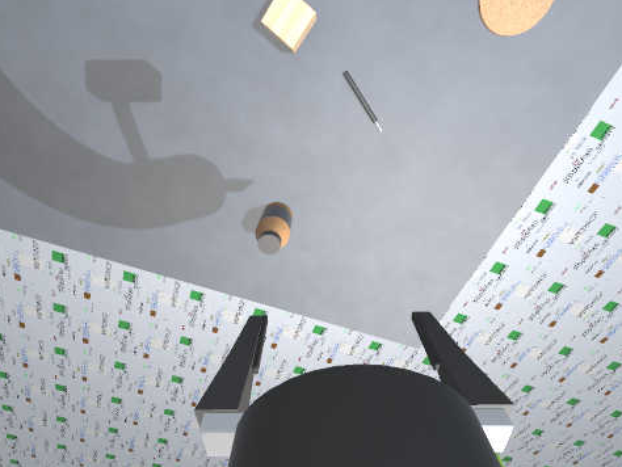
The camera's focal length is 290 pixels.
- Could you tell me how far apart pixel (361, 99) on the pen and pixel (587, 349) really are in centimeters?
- 226.3 centimeters
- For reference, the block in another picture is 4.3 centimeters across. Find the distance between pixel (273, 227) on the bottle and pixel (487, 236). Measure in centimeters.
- 35.5 centimeters
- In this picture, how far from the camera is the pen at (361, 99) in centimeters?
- 38.8 centimeters
